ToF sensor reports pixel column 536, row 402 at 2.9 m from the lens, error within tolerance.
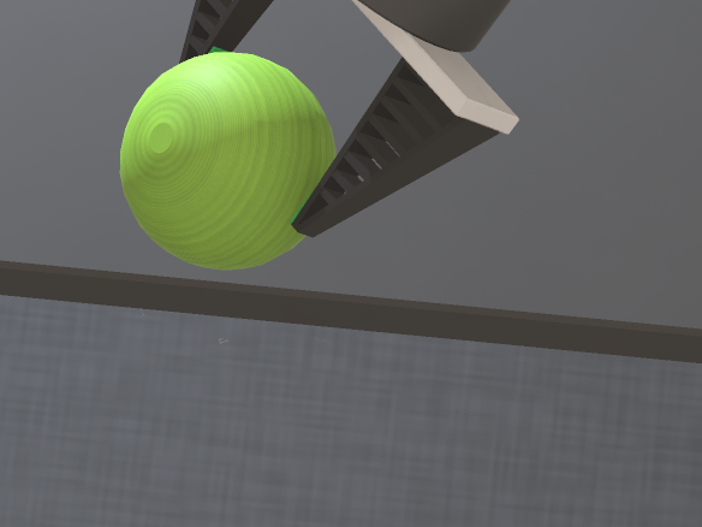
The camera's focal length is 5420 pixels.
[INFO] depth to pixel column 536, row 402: 2.9 m
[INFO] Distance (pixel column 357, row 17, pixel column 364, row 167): 0.4 m
